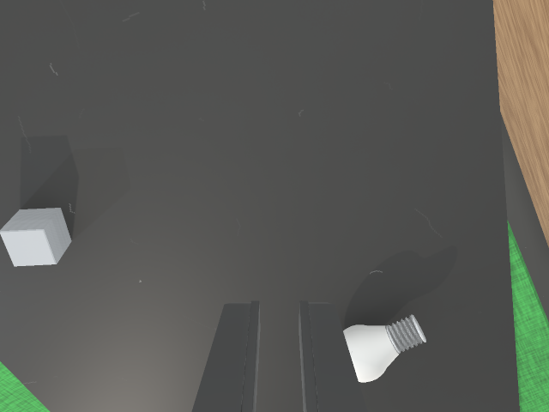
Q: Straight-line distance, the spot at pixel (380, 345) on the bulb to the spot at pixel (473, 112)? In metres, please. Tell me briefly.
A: About 0.131 m.
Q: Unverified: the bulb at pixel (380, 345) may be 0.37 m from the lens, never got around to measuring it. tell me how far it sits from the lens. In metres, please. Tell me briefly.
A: Roughly 0.236 m from the viewpoint.
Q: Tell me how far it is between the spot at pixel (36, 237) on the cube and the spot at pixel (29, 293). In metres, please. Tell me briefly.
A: About 0.061 m apart.
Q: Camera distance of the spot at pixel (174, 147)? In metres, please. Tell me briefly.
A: Close to 0.198 m.
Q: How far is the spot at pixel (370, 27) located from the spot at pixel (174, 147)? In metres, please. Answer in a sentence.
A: I'd say 0.1 m.
